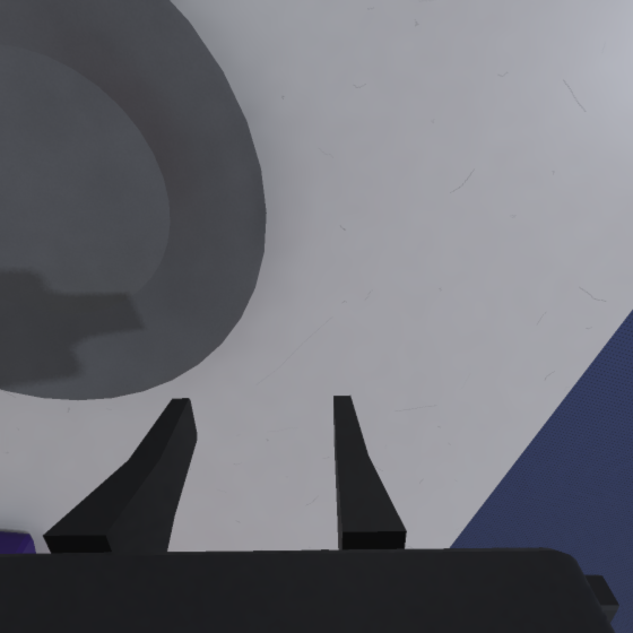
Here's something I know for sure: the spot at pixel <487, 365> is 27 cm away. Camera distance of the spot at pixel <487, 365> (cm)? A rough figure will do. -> The distance between the lens and the spot at pixel <487, 365> is 27 cm.
